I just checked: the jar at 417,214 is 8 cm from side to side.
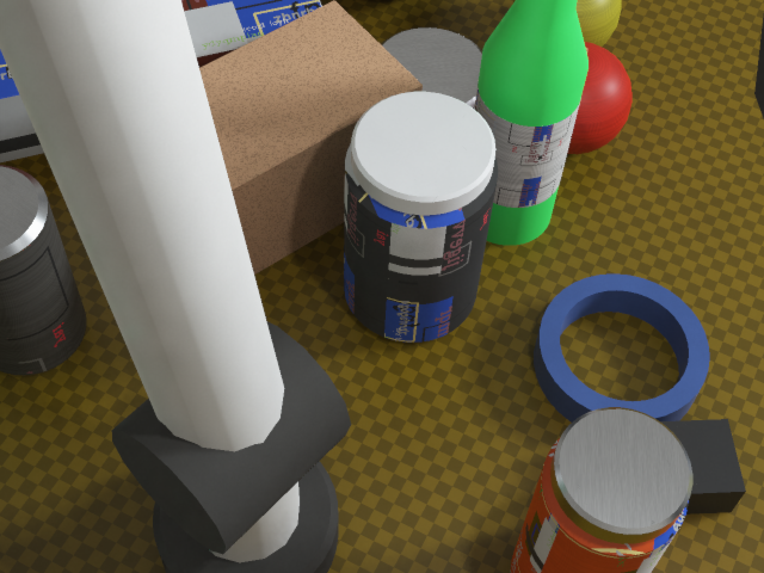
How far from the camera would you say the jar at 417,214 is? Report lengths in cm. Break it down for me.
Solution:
Real size ~ 8.0 cm, as given
Edge pixels: (344, 215), (489, 218)
Size in pixels = sqrt((489 - 344)**2 + (218 - 215)**2) = 145 px
Focal length ~ 1170 px
Distance = focal length * real size / size in pixels = 1170 * 8.0 / 145 = 64.6 cm
